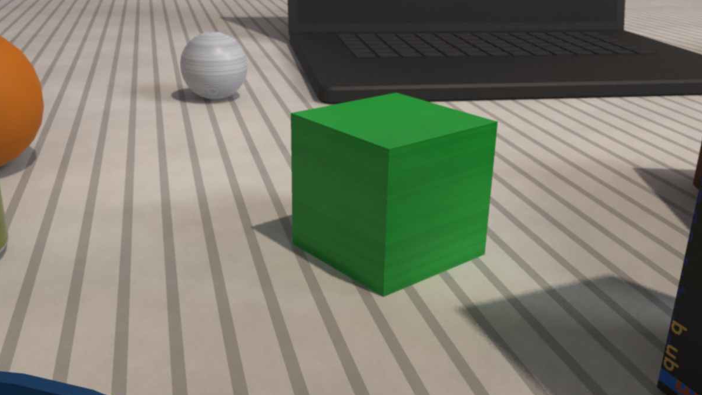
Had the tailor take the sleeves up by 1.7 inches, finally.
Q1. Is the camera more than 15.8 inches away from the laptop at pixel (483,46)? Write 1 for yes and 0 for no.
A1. 1

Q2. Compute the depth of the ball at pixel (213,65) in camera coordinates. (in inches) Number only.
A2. 18.5

